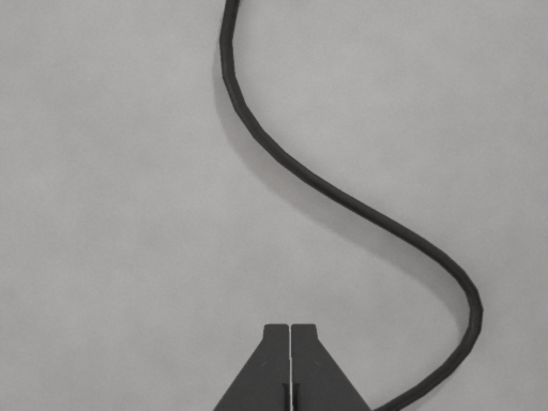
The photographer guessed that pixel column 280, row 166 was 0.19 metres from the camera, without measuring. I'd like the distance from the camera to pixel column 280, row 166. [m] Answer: About 0.179 metres
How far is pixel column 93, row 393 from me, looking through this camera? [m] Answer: About 0.199 metres
